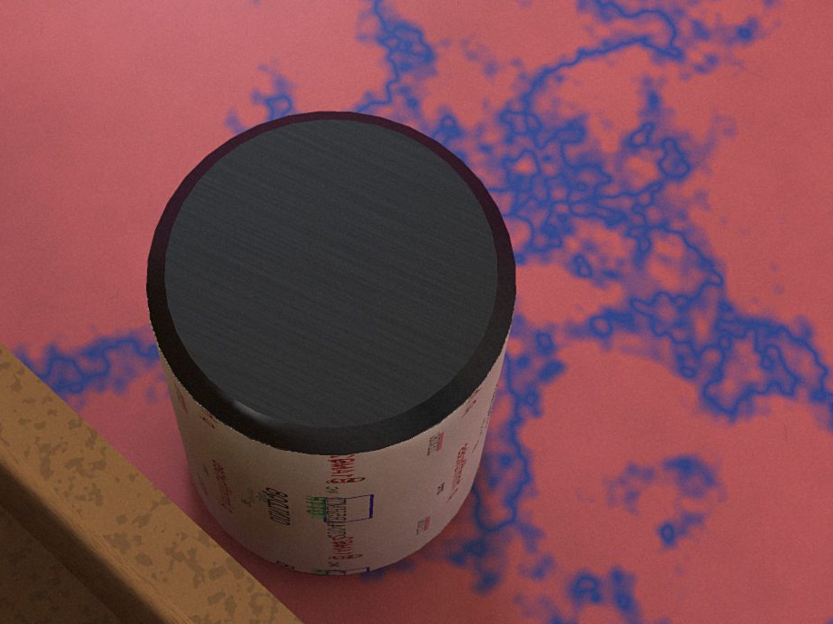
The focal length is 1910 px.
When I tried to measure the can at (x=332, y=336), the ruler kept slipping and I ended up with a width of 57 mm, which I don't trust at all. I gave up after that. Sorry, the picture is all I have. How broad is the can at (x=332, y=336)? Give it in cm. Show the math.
Depth ≈ 38.2 cm
Edges: (147, 300), (497, 380)
Size in the image = √((497 − 147)² + (380 − 300)²) = 359 px
Actual size = depth × size in the image ÷ focal length = 38.2 × 359 ÷ 1910 = 7.2 cm
